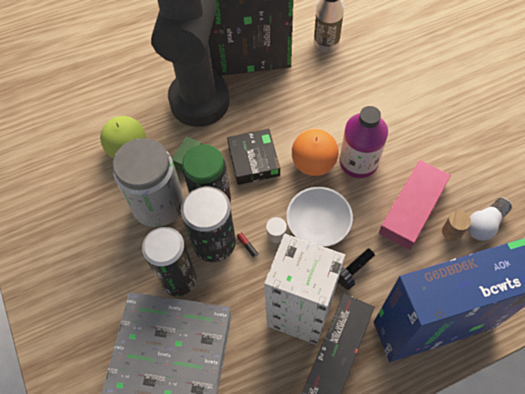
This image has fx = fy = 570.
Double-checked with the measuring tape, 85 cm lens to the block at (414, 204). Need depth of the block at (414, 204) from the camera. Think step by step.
Distance from the camera = 85.0 cm (your figure)
No estimate is needed, so the answer is 85.0 cm.
